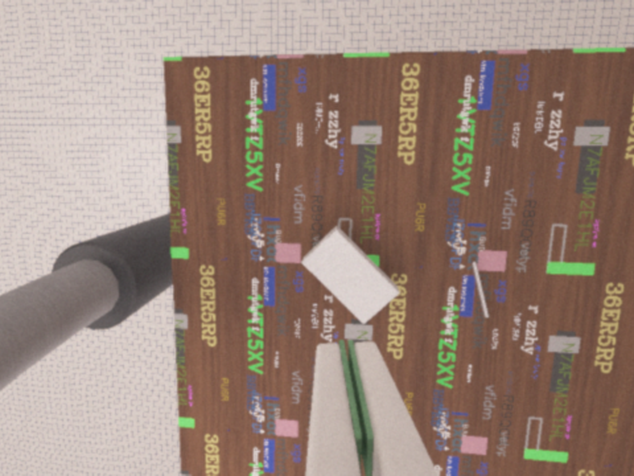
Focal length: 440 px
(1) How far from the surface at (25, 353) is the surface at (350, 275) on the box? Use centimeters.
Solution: 25.4 cm
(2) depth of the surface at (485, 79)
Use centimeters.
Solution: 37.9 cm
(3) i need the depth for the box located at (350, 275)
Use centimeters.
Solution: 39.6 cm
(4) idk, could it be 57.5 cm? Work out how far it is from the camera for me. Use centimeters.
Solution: 39.6 cm
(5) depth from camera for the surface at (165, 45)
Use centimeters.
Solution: 119.9 cm
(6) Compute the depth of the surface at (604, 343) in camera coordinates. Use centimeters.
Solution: 41.3 cm
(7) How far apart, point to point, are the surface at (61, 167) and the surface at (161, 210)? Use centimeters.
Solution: 33.3 cm
